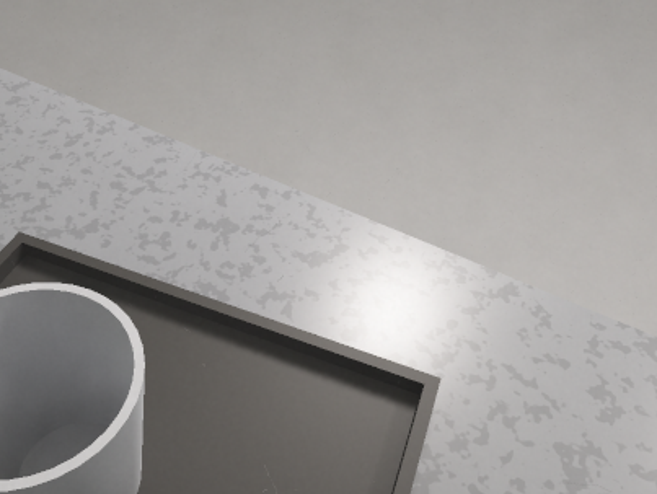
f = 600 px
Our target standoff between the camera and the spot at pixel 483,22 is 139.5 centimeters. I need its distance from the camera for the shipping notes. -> Somewhere near 262.3 centimeters.
